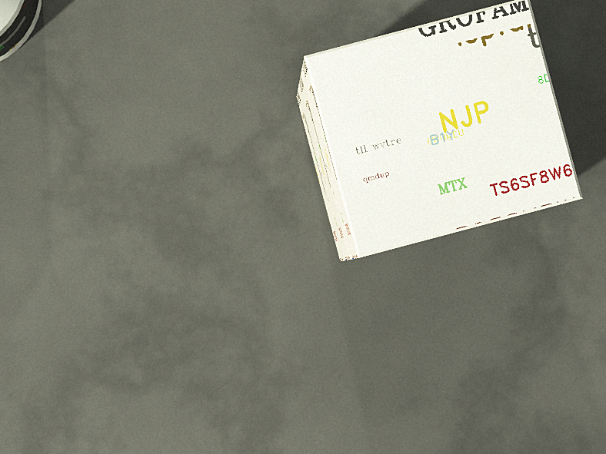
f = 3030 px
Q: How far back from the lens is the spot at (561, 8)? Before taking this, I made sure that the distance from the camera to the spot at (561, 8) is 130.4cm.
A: 130.4cm
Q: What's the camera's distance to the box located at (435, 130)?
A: 105.9cm
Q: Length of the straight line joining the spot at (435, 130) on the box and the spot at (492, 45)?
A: 3.6cm
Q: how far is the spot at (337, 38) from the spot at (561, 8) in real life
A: 9.7cm
